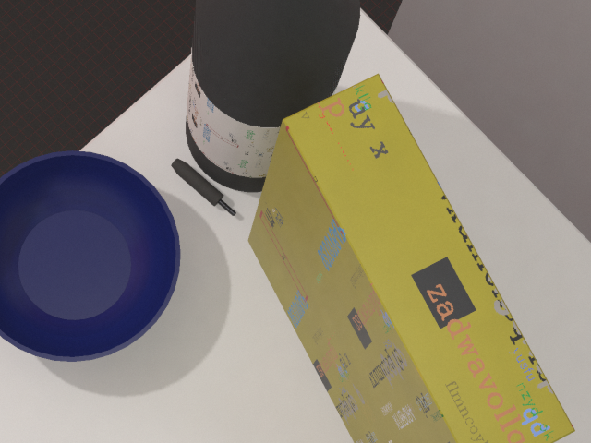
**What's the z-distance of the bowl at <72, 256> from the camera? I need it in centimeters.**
106.4 cm

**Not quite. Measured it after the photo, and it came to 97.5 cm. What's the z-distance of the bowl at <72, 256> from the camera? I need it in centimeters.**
97.5 cm

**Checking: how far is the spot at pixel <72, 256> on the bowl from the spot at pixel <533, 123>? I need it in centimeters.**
61.5 cm

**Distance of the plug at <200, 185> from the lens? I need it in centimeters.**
98.6 cm

